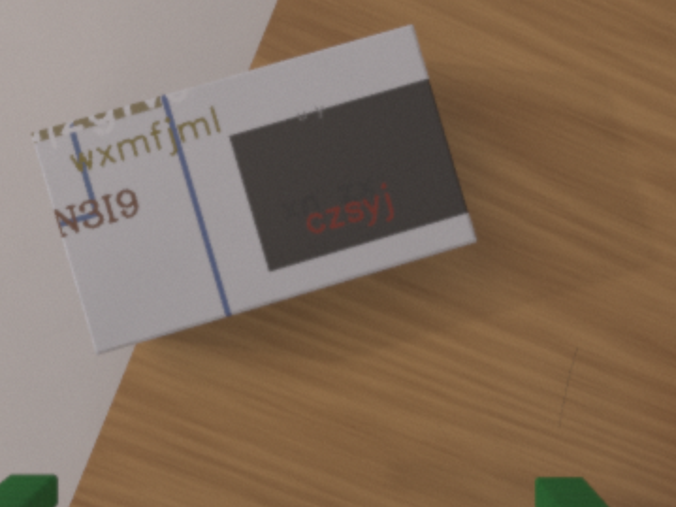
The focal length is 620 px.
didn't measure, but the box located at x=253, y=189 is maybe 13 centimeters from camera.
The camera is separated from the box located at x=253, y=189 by 15 centimeters.
